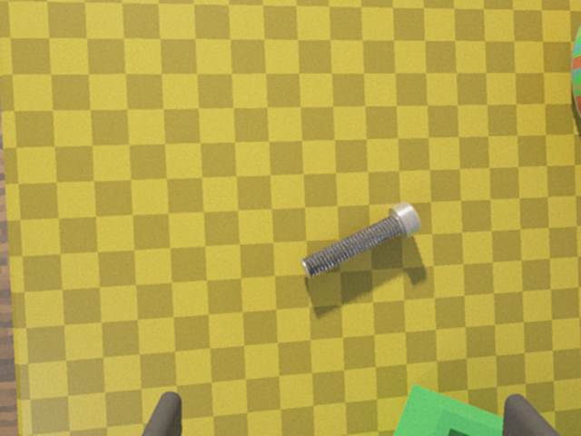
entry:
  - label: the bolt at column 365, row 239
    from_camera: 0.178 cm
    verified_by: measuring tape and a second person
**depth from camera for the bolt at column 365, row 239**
0.178 cm can't be right. It looks like about 0.178 metres.

